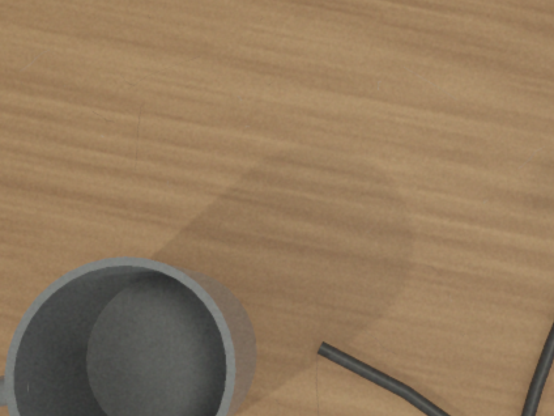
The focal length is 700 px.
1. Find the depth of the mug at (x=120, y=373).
31.4 centimeters.
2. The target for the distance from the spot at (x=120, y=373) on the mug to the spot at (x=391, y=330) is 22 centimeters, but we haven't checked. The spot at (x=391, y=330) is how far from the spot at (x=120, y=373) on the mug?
12 centimeters.
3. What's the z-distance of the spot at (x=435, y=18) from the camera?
33 centimeters.
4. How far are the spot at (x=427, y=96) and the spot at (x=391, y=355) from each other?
12.1 centimeters.
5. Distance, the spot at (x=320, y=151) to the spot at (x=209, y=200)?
5.6 centimeters.
